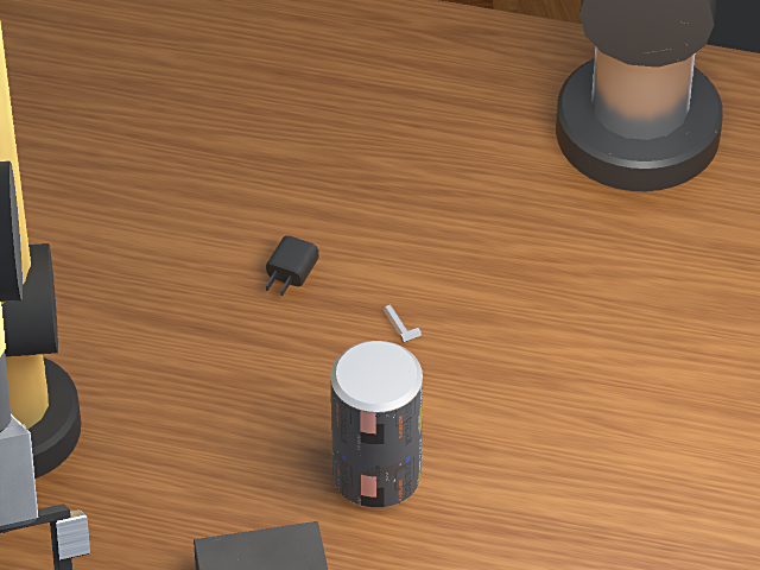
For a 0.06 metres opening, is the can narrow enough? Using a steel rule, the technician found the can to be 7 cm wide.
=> No
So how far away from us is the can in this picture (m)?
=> 2.37 metres
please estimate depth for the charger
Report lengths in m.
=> 2.6 metres
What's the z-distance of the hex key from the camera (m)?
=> 2.57 metres
